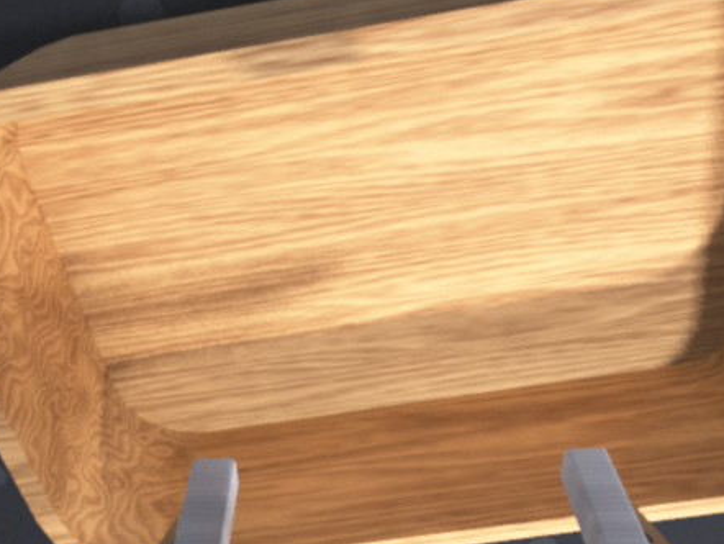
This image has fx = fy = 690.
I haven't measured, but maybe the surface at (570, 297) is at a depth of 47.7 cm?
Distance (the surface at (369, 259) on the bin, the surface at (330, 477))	7.8 cm
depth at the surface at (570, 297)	25.2 cm
